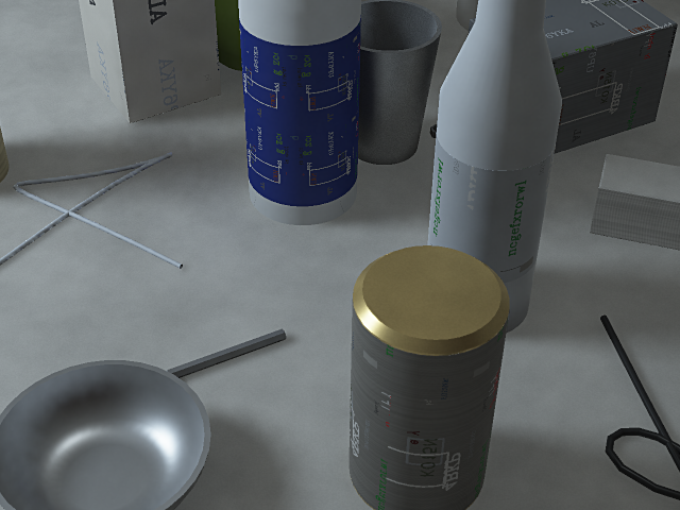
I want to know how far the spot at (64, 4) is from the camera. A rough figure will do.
35 in
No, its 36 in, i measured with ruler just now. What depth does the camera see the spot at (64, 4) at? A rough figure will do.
36 in
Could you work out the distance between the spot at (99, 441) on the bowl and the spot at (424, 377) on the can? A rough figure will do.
8 in
